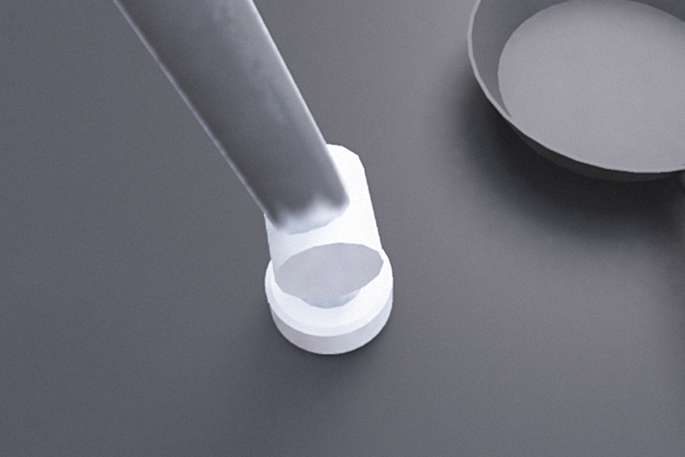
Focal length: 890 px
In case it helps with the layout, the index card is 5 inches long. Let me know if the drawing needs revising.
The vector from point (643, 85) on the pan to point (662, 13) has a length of 3 inches.
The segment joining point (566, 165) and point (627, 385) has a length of 7 inches.
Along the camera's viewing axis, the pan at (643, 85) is 27 inches out.
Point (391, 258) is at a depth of 24 inches.
